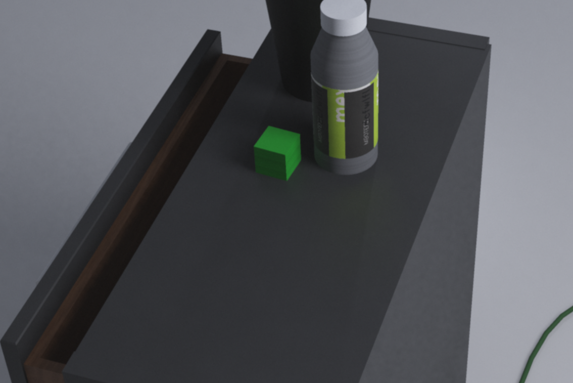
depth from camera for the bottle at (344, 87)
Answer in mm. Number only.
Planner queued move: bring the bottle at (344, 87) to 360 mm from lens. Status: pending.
866

